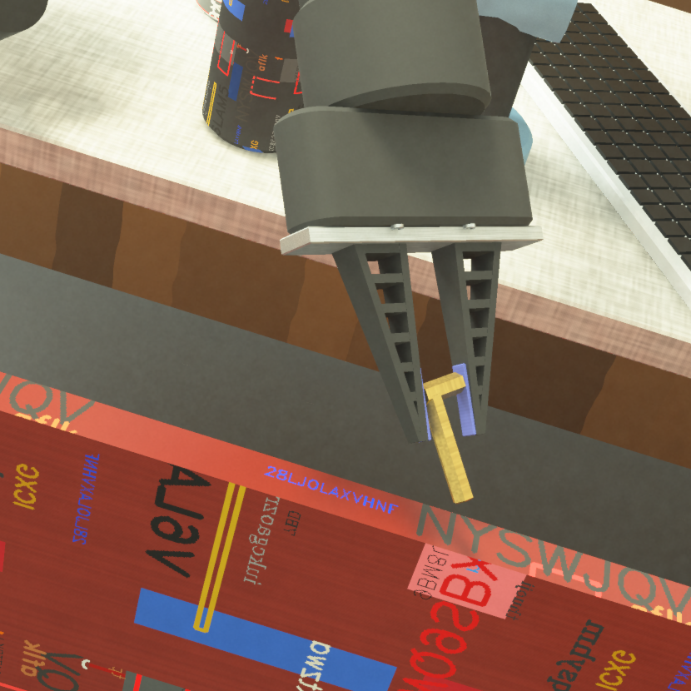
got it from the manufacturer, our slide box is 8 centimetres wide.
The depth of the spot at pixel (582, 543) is 164.1 centimetres.
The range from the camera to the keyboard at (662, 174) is 99.8 centimetres.
